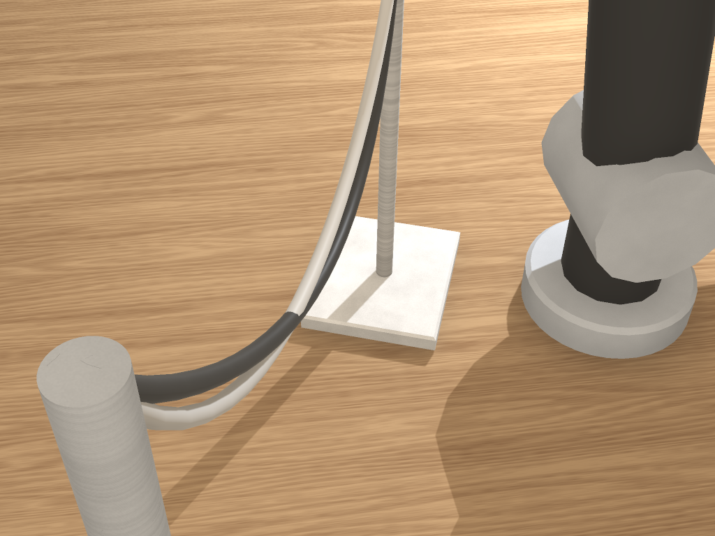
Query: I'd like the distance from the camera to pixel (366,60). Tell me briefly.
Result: 1.087 metres, roughly.
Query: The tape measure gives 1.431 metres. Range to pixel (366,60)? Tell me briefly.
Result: 1.431 metres, going by the figure you gave.
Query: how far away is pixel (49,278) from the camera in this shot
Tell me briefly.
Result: 1.11 metres.
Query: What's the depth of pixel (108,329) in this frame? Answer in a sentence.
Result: That's 1.056 metres.
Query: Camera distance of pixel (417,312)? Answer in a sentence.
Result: The camera is 1.051 metres from pixel (417,312).
